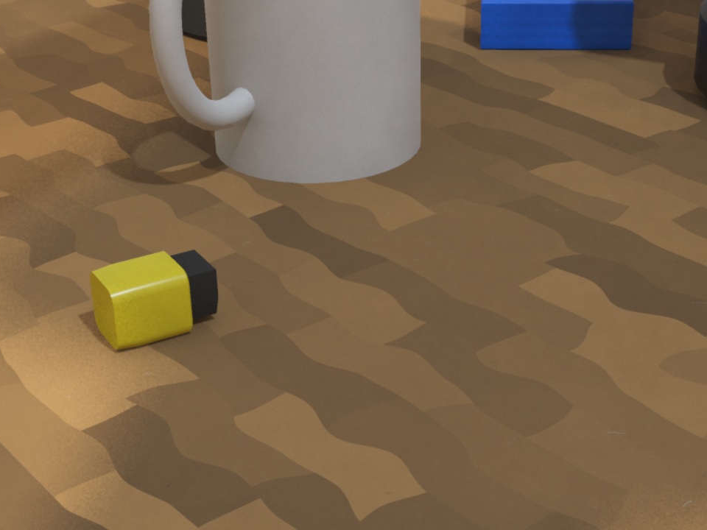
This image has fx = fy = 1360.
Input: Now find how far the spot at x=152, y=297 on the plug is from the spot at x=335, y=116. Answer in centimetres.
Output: 11.9 cm
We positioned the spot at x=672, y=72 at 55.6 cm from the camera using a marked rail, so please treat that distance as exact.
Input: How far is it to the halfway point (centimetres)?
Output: 27.8 cm
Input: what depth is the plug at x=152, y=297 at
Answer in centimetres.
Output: 36.1 cm
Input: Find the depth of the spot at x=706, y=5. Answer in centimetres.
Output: 52.3 cm
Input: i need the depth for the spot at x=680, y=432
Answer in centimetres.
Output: 32.4 cm
